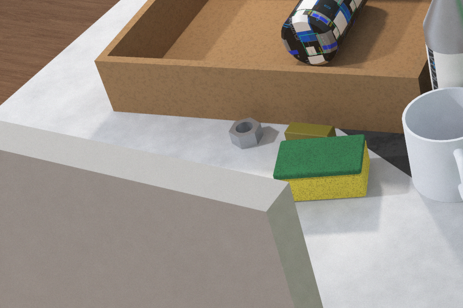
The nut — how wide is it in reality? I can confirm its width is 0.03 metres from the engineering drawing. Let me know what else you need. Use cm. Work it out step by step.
Real size = 3.0 cm, as given
No estimate is needed, so the answer is 3.0 cm.
